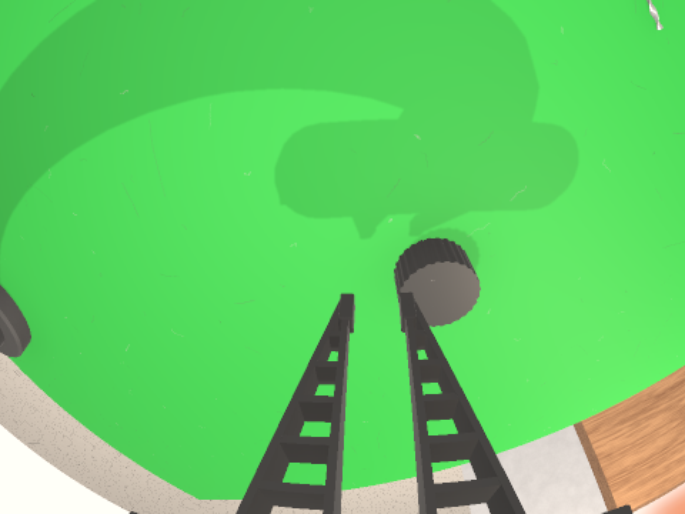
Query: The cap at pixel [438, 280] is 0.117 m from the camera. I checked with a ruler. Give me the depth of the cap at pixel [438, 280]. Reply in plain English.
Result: The depth is 0.117 m.
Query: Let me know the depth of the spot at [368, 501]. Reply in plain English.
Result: It's 1.524 m away.
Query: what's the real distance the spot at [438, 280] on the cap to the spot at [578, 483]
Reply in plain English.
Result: 1.186 m
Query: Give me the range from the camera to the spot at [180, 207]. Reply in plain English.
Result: Depth: 0.121 m.
